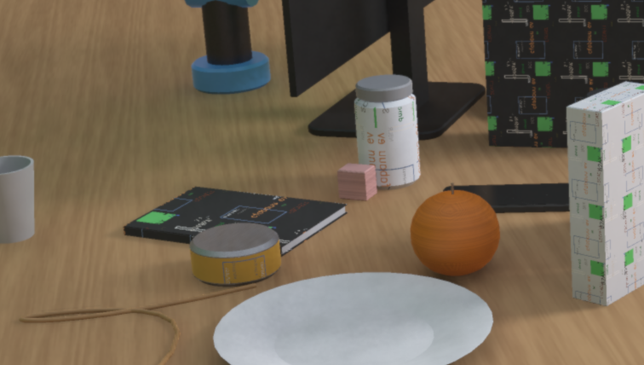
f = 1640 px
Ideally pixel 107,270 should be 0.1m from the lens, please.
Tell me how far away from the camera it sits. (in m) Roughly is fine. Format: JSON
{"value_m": 1.6}

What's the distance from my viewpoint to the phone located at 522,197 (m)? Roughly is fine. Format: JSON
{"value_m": 1.7}

